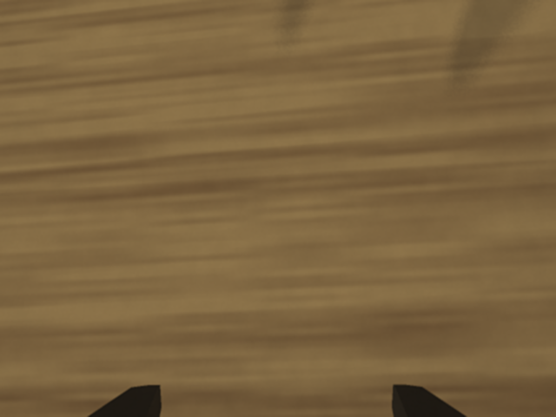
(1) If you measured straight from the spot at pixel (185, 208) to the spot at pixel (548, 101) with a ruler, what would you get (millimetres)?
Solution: 82 millimetres
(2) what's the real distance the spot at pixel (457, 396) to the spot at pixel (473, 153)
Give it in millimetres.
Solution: 51 millimetres
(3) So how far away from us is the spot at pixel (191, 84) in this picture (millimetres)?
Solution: 127 millimetres
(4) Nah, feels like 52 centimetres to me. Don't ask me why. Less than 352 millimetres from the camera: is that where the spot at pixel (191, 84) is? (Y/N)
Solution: Y
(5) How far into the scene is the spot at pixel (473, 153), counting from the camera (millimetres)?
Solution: 116 millimetres
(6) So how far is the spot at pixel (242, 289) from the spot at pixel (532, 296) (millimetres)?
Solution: 60 millimetres
